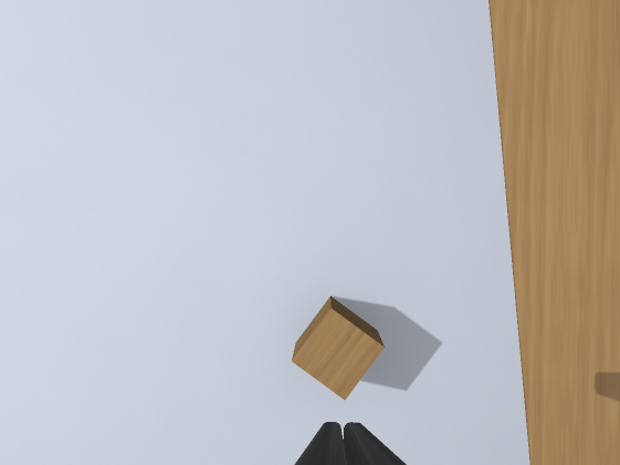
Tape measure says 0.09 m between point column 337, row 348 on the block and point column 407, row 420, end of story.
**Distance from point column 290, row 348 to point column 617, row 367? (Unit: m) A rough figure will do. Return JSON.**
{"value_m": 0.23}

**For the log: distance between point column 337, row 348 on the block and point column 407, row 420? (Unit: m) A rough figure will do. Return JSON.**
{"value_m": 0.09}

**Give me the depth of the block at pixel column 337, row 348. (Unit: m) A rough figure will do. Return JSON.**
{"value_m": 0.29}

